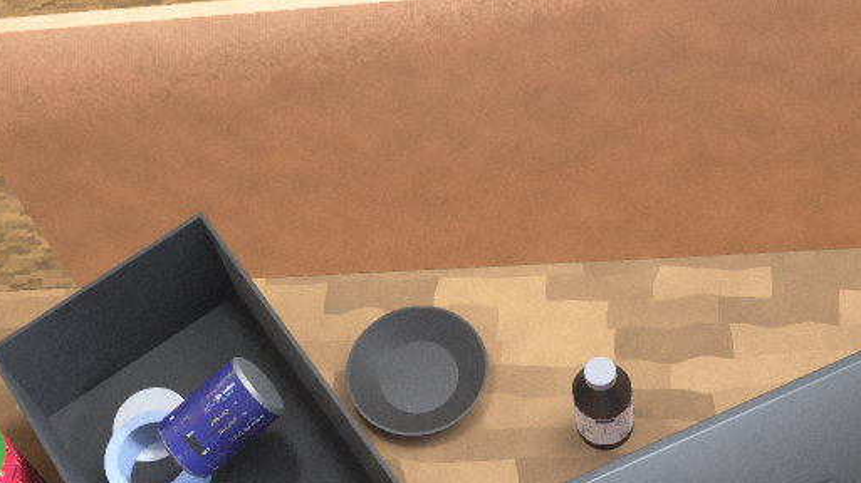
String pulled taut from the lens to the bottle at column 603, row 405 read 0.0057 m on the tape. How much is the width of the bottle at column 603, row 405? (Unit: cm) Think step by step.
0.0057 m can't be right, so I'll go by the picture.
Depth ≈ 158.9 cm
Endpoints: (574, 407), (632, 399)
Apparent span = √((632 - 574)² + (407 - 399)²) = 59 px
Focal length ≈ 1640 px
True span = depth × apparent span / focal length = 158.9 × 59 / 1640 = 5.7 cm
